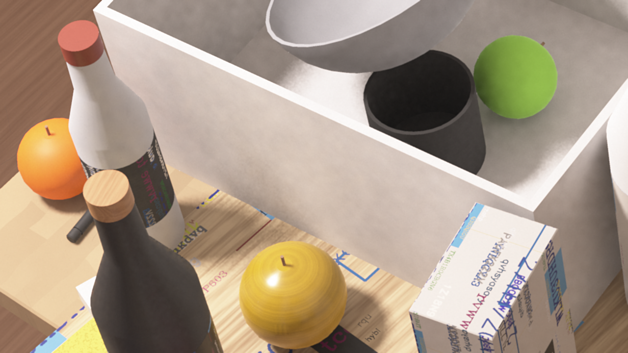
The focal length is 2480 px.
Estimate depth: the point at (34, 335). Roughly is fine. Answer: 2.8m
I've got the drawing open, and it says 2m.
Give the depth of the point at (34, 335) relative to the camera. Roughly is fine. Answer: 2m
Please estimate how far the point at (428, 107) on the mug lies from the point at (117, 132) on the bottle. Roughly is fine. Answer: 0.2m
